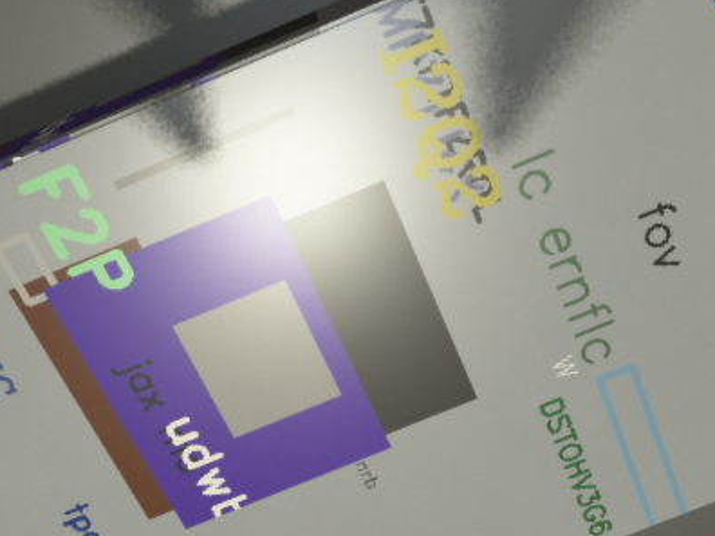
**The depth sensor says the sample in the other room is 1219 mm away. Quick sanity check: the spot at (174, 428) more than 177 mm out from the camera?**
Yes

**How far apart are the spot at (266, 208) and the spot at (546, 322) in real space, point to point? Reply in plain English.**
The segment joining the spot at (266, 208) and the spot at (546, 322) has a length of 66 mm.

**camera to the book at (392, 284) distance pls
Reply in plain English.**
The book at (392, 284) has a depth from the camera of 200 mm.

